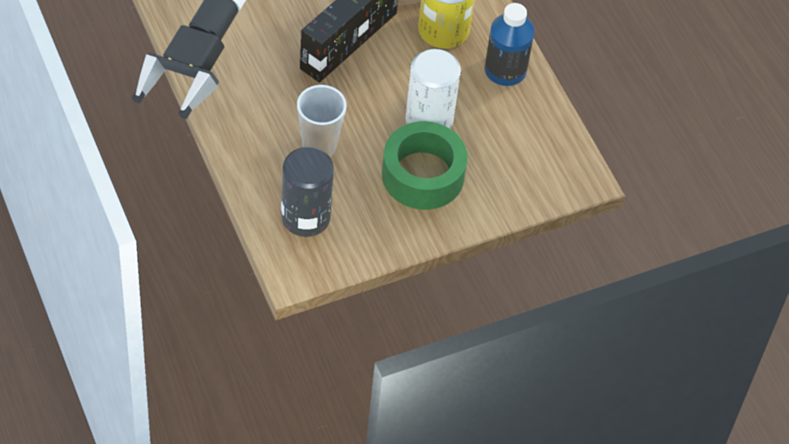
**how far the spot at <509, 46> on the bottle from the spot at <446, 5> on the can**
0.11 m

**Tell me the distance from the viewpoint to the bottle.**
2.85 m

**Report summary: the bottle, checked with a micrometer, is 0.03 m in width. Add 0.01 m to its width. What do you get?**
0.04 m

